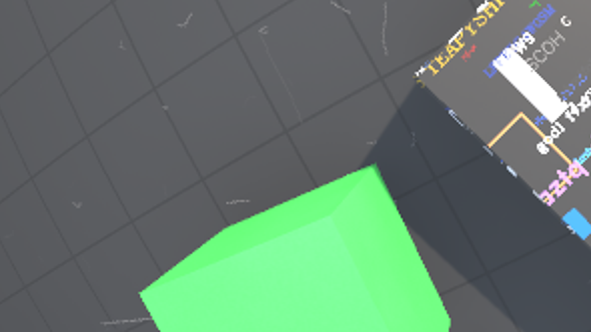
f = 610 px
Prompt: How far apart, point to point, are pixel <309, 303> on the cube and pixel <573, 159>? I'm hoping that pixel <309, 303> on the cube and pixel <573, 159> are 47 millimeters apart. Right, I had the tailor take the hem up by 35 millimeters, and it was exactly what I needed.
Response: roughly 60 millimeters

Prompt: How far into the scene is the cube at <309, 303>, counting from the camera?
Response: About 116 millimeters.

